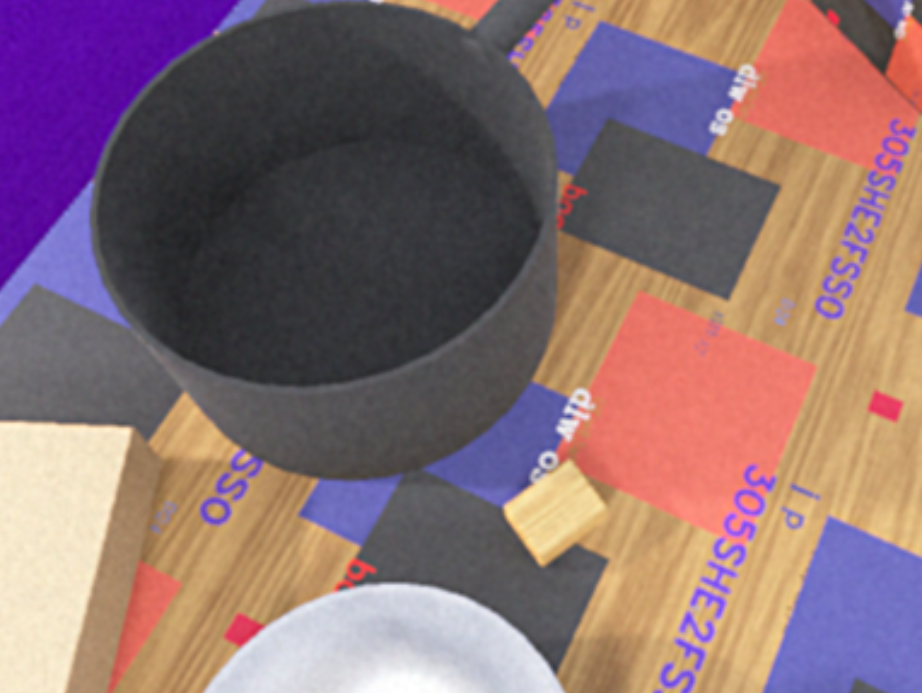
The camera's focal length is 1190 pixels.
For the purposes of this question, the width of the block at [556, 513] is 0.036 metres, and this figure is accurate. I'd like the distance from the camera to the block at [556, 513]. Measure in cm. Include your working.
Actual span ≈ 3.6 cm (from the question)
Edge pixels: (523, 536), (589, 488)
Span in pixels = √((589 - 523)² + (536 - 488)²) = 82 px
Depth = focal length · actual span / span in pixels = 1190 · 3.6 / 82 = 52.2 cm
